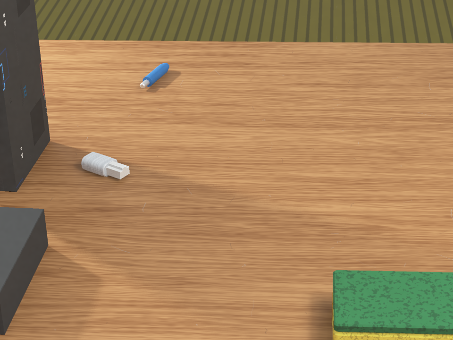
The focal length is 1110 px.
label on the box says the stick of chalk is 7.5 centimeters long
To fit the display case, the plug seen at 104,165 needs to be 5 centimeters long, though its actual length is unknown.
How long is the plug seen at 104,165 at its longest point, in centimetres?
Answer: 4.2
